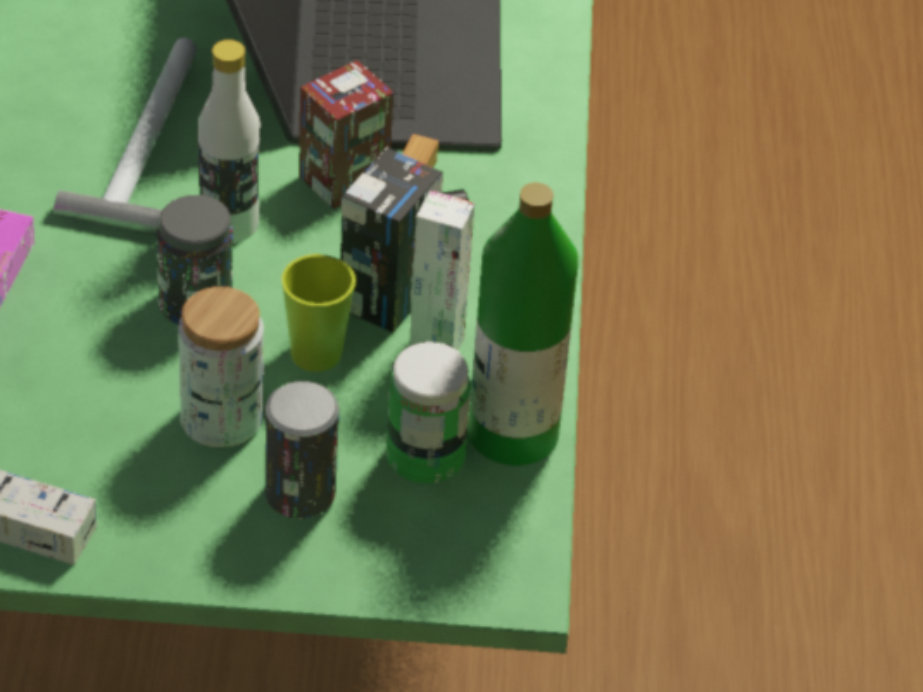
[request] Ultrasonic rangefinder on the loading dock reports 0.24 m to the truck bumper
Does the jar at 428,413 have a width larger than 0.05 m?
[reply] yes
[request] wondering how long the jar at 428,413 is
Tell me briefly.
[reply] The span of the jar at 428,413 along its longest direction is 0.13 m.
